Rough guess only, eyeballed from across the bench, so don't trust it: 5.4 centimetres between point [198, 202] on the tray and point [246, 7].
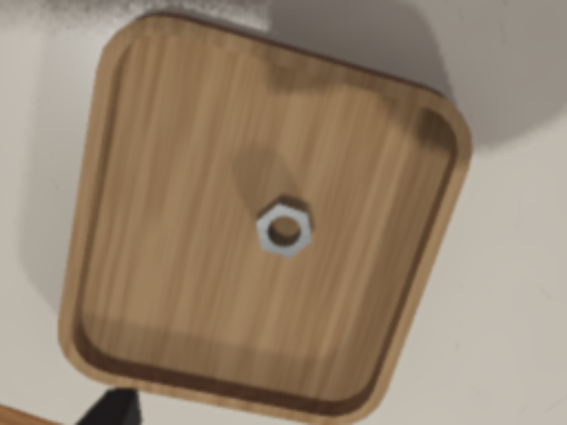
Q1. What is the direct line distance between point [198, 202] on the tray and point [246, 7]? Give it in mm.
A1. 73

